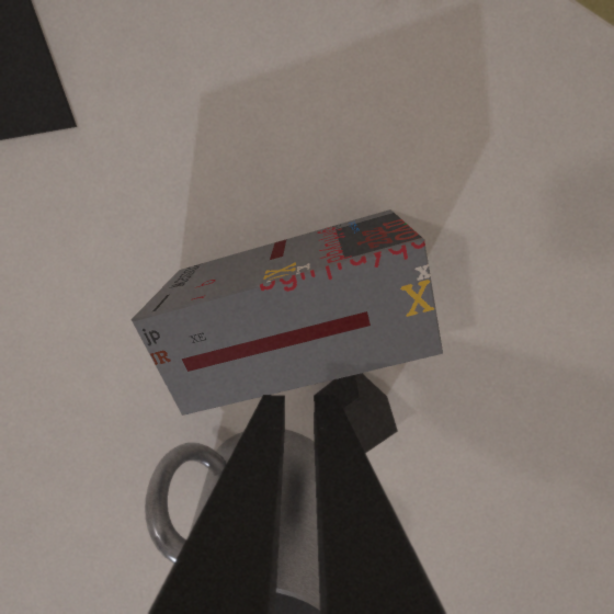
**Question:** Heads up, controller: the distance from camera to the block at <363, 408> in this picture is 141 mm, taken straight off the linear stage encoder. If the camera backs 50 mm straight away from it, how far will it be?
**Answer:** 191 mm

